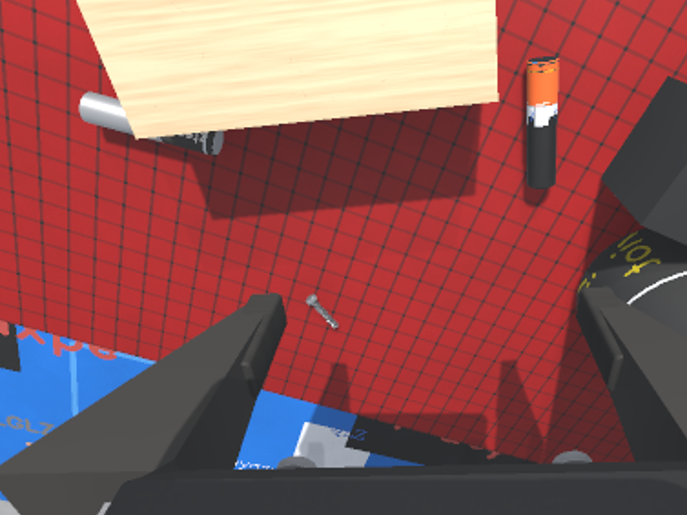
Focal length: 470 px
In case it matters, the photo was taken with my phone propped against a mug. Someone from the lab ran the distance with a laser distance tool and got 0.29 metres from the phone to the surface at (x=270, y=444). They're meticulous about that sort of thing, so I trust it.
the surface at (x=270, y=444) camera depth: 0.29 metres
